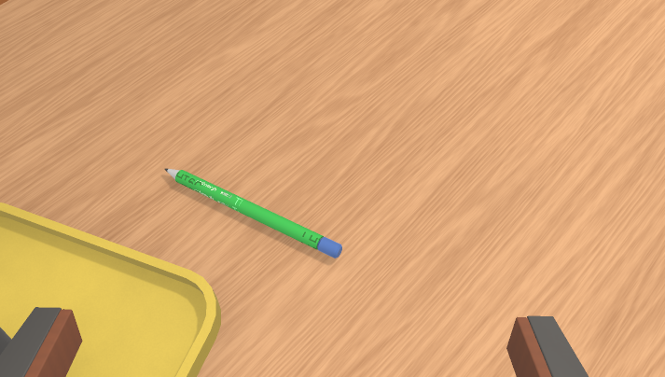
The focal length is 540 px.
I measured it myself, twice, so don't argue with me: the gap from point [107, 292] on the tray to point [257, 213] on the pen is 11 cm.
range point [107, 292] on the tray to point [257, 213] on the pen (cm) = 11
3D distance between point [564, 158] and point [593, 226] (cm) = 6
